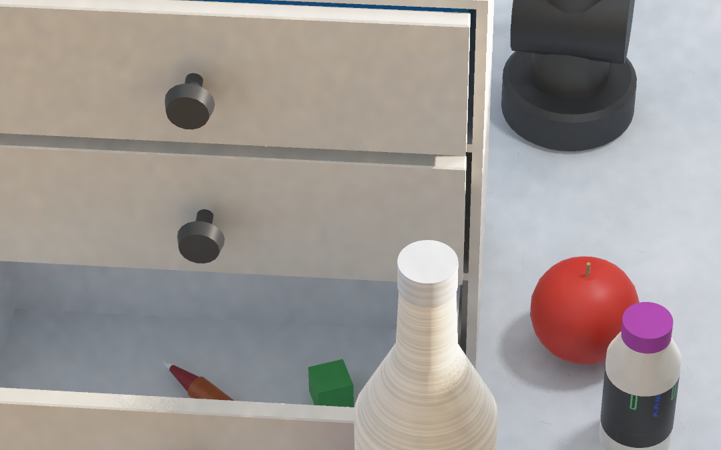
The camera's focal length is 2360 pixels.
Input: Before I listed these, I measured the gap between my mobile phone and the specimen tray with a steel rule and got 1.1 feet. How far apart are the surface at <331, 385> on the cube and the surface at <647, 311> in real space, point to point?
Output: 0.7 feet
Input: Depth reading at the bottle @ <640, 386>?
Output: 4.6 feet
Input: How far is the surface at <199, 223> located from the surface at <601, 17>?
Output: 1.2 feet
